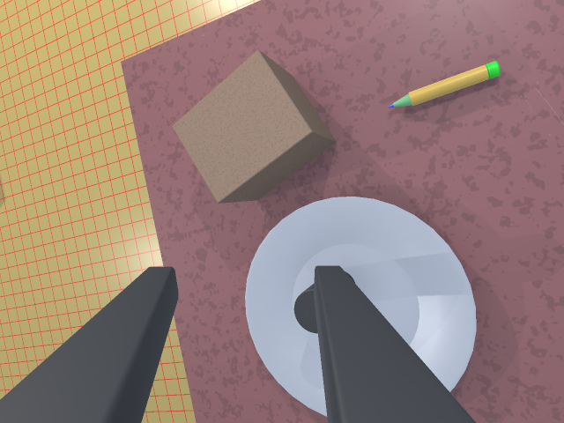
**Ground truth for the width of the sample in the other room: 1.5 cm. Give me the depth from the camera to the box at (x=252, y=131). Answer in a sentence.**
The distance between the lens and the box at (x=252, y=131) is 35.2 cm.

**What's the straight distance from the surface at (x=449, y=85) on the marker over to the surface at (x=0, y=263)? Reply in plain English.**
Straight-line distance, the surface at (x=449, y=85) on the marker to the surface at (x=0, y=263): 171.8 cm.

